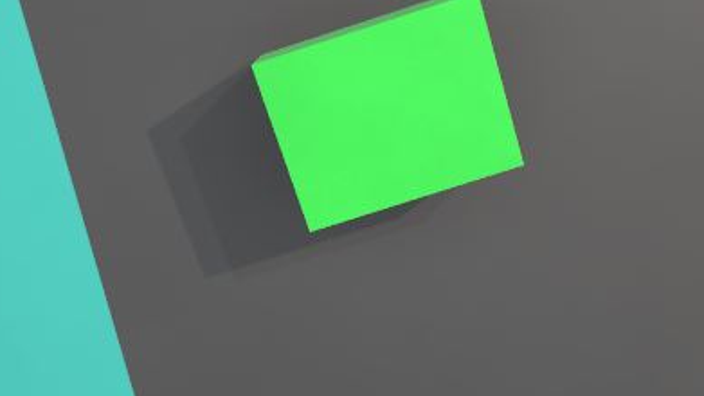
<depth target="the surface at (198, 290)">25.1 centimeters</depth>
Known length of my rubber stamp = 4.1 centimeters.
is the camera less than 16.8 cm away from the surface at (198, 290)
No.
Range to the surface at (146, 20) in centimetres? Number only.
23.2
